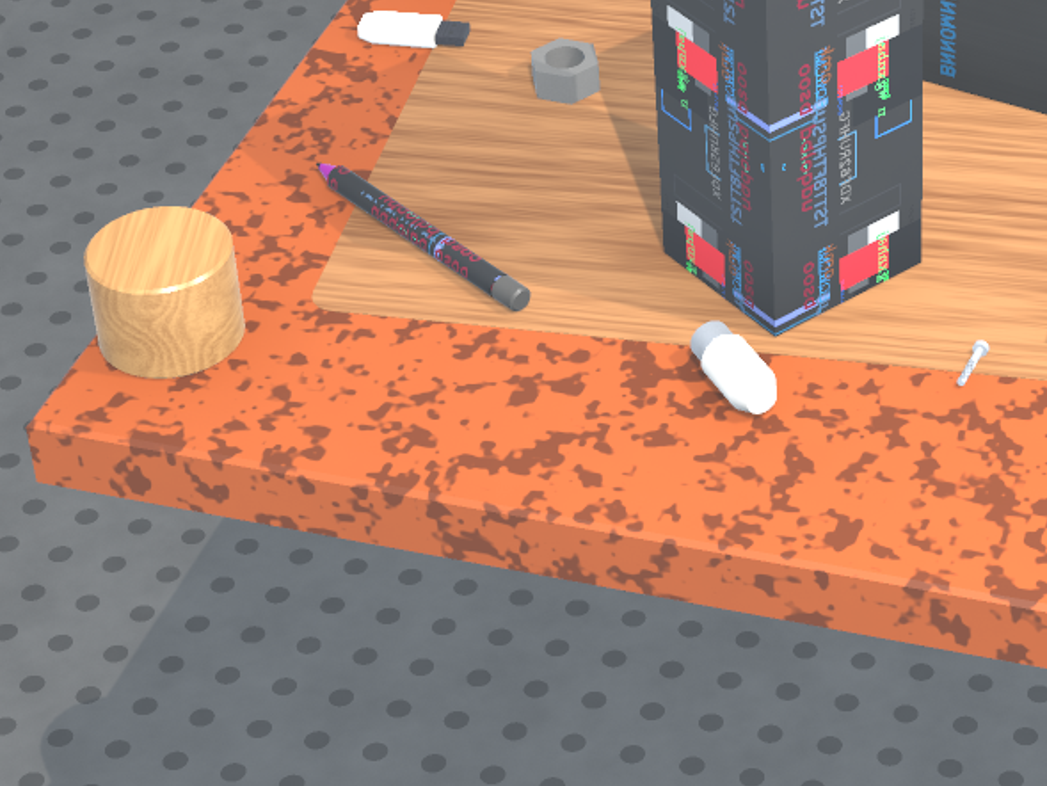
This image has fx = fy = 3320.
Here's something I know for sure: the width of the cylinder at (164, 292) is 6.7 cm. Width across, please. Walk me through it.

Actual size = 6.7 cm (given)
There's nothing to calculate: the width is 6.7 cm.
